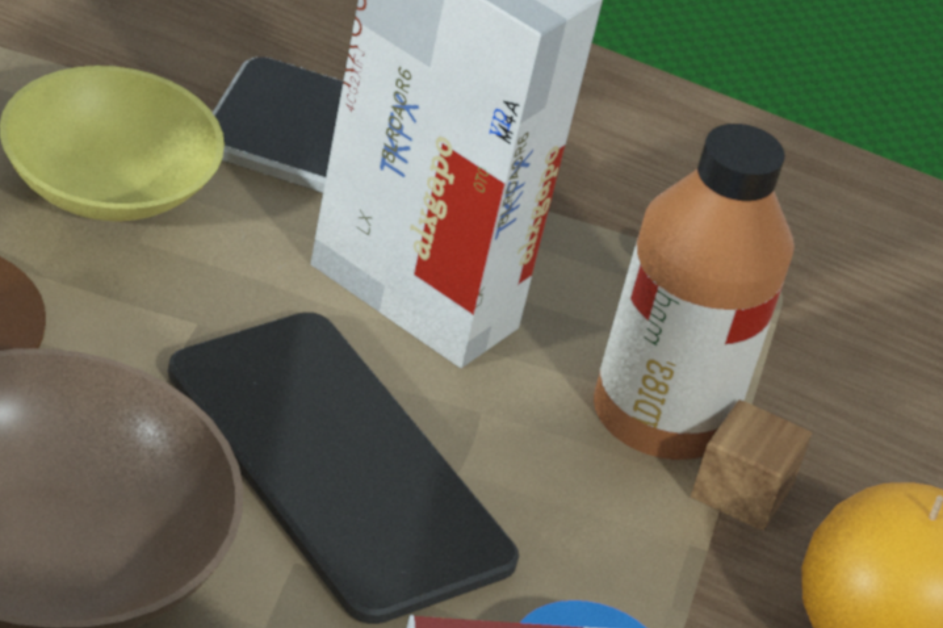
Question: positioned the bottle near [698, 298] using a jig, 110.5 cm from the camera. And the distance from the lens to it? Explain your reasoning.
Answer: Depth = 110.5 cm (as stated)
There's nothing to calculate: the depth is 110.5 cm.
